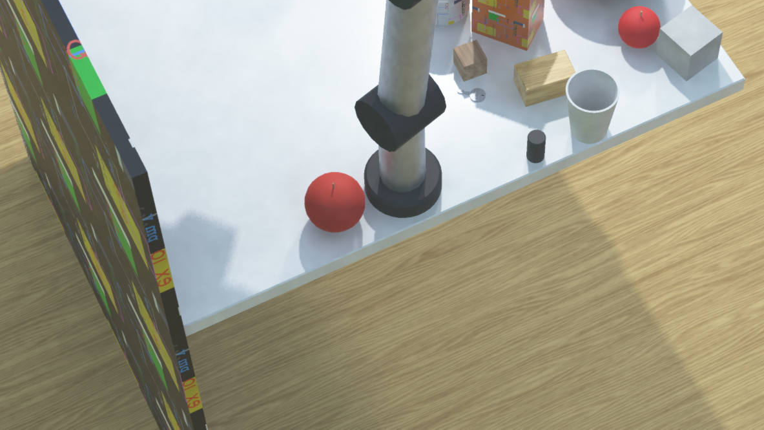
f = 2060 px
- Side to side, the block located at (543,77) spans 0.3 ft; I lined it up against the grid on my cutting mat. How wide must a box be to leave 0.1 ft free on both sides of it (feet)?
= 0.5
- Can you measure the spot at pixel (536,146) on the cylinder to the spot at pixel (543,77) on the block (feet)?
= 0.4
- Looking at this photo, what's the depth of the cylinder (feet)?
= 10.1
